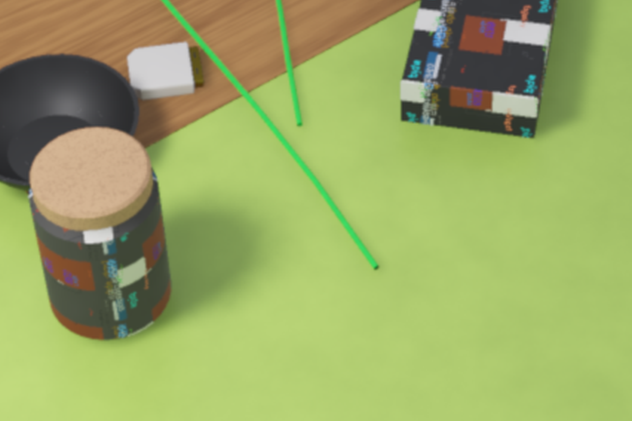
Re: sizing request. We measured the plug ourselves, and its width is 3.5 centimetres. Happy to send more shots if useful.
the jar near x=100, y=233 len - 9.7 centimetres
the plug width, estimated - 3.5 centimetres
